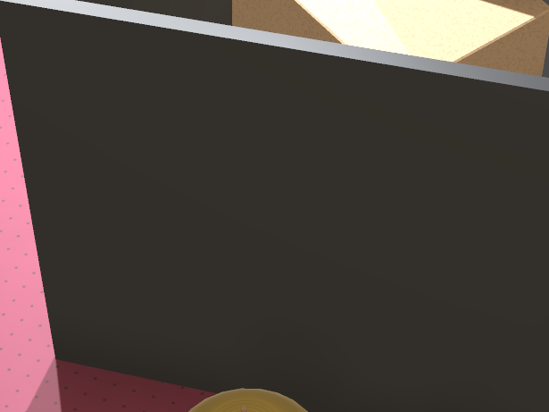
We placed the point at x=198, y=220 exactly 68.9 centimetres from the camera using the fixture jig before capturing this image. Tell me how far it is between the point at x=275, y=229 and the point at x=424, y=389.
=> 9.5 centimetres
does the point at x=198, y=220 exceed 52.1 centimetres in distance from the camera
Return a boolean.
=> true
